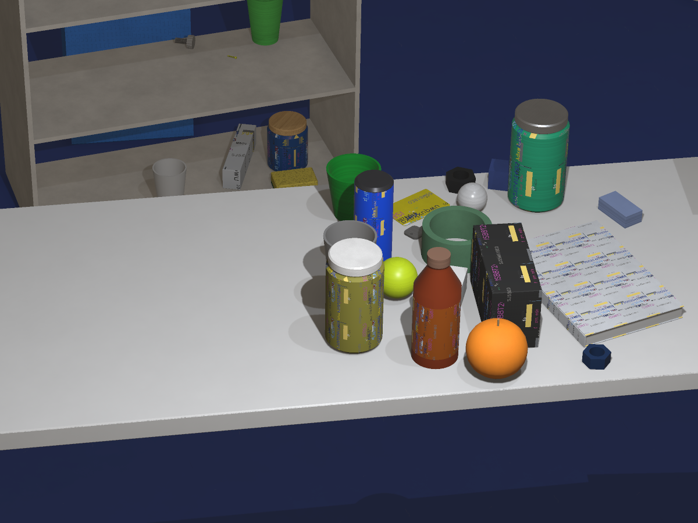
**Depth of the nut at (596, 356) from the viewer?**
3.17 m or so.

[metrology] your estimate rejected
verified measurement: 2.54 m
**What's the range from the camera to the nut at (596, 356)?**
That's given as 2.54 m.

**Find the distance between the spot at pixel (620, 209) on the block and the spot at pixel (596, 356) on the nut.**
0.27 m

